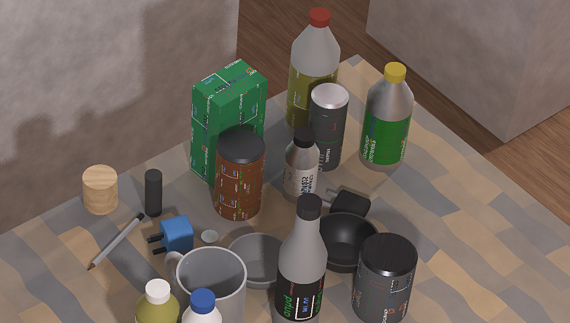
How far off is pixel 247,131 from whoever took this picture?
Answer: Approximately 1.87m.
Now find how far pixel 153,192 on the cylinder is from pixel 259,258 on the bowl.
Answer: The distance is about 0.17m.
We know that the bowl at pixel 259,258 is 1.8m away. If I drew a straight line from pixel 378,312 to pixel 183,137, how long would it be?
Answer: I get 0.84m.
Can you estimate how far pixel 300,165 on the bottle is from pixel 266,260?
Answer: It comes to 0.13m.
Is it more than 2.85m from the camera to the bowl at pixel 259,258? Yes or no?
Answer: no
